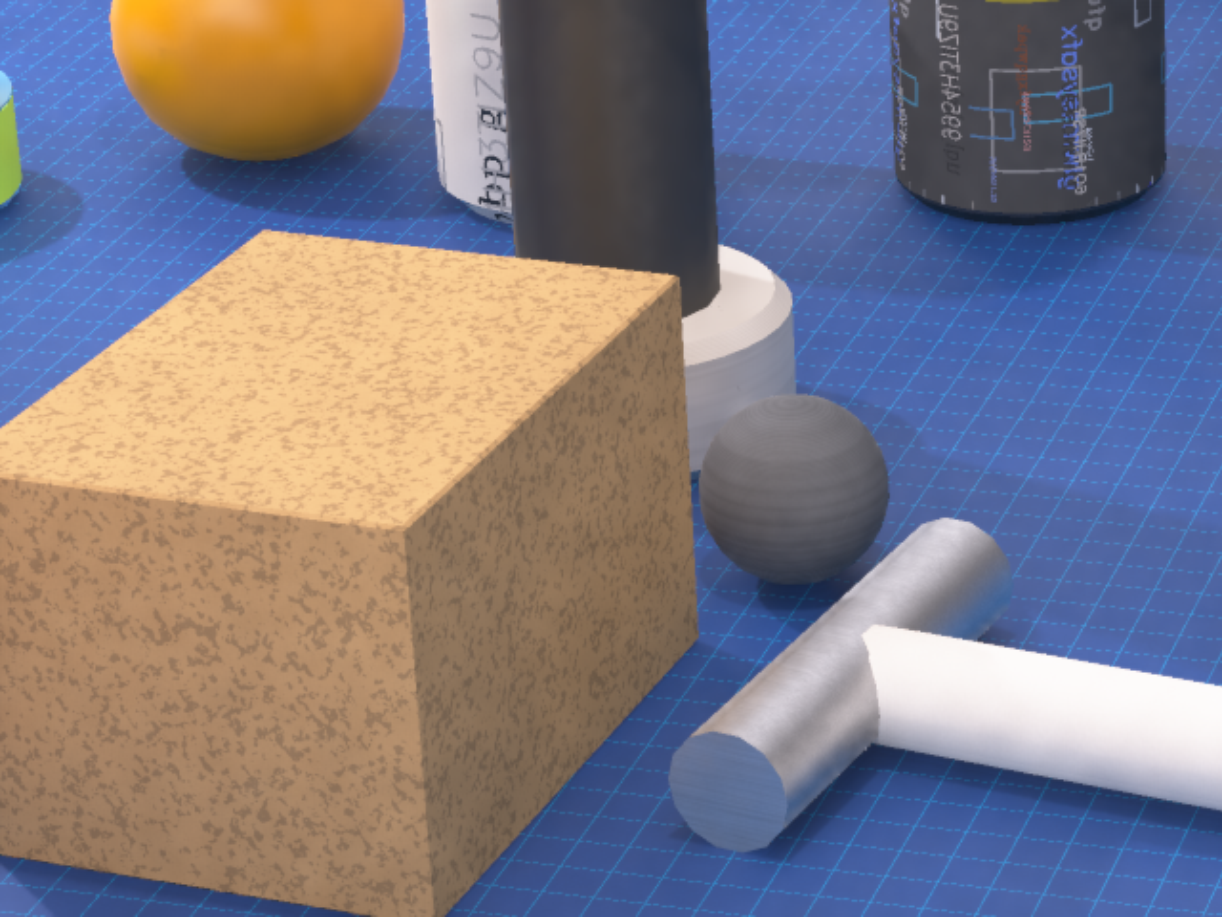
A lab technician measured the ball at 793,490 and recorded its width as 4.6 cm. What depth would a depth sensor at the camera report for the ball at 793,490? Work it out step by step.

True span = 4.6 cm, as given
Edge pixels: (699, 489), (888, 489)
Span in the image = 888 - 699 = 189 px
Focal length: about 4760 px
Depth = focal length * true span / span in the image = 4760 * 4.6 / 189 = 115.9 cm
